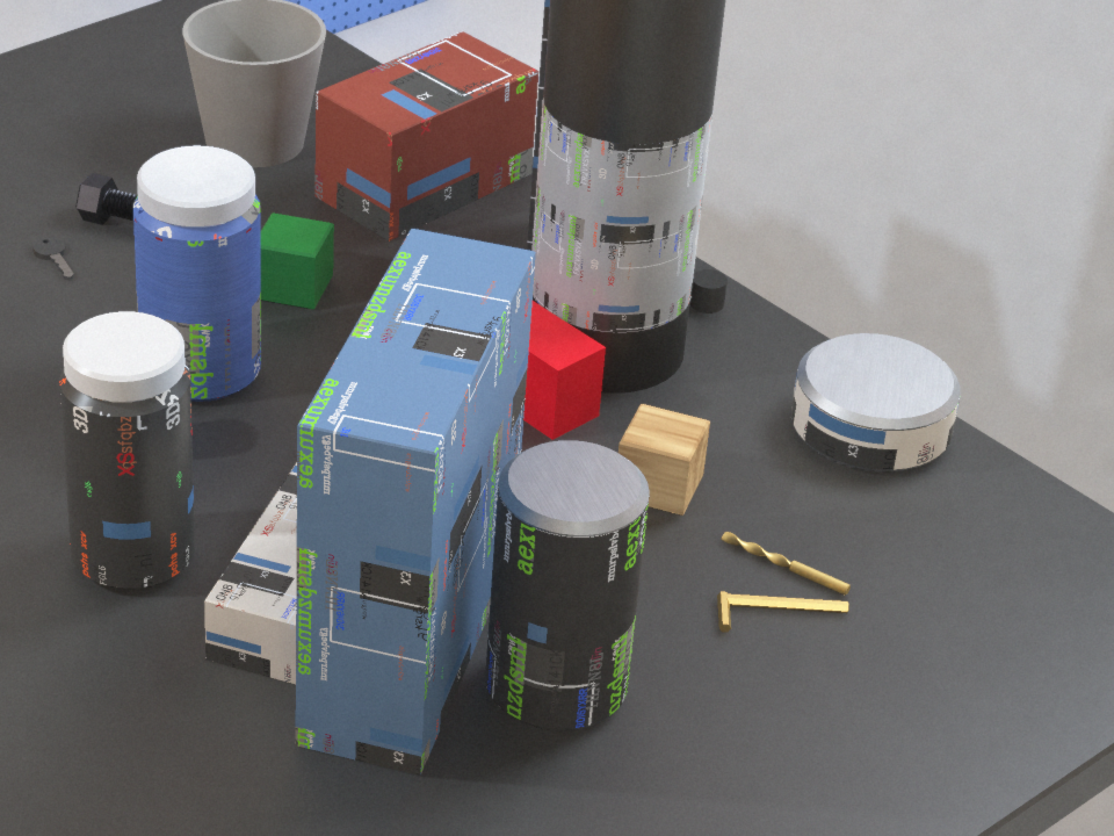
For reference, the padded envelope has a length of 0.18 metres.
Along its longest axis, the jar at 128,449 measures 0.134 metres.
